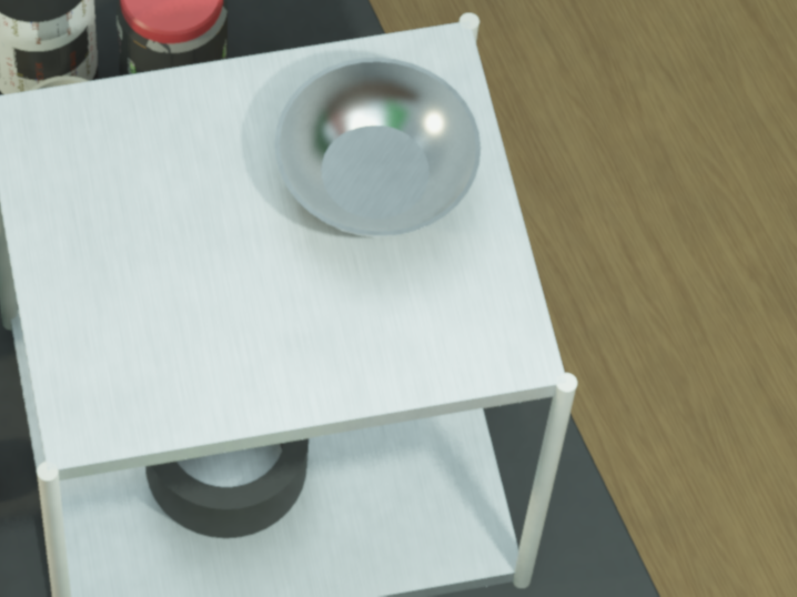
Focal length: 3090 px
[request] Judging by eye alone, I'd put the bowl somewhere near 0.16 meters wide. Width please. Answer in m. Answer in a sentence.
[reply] Measured across, the bowl comes to 0.12 meters.
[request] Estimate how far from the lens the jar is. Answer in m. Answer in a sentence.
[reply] The camera is separated from the jar by 2.11 meters.
